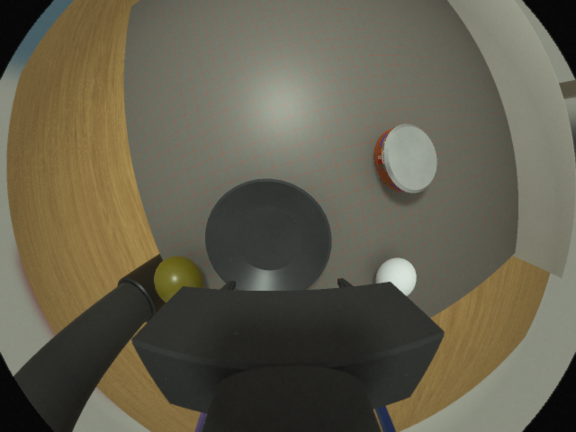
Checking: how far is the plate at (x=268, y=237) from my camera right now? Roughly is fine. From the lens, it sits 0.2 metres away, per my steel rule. 0.2 metres.
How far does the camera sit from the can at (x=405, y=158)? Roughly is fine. Roughly 0.16 metres.
